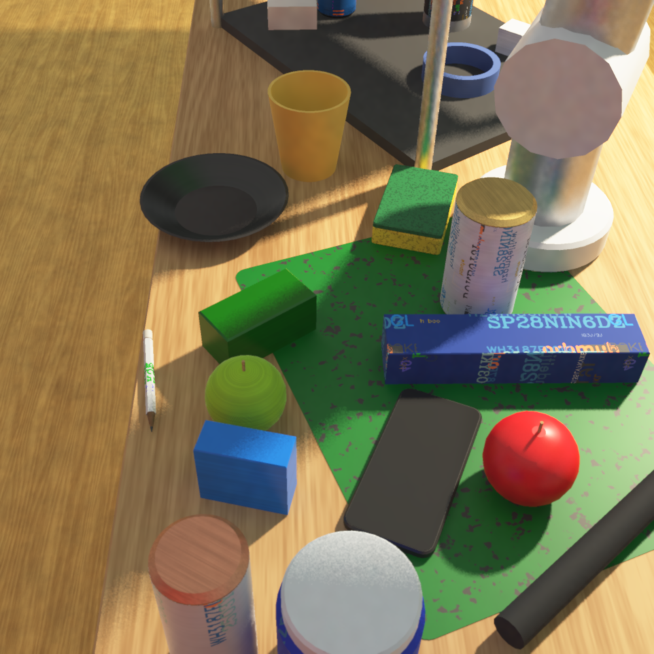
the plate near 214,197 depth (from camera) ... 35 inches
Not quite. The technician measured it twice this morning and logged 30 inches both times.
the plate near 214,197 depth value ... 30 inches
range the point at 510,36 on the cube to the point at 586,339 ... 18 inches
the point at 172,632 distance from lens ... 16 inches
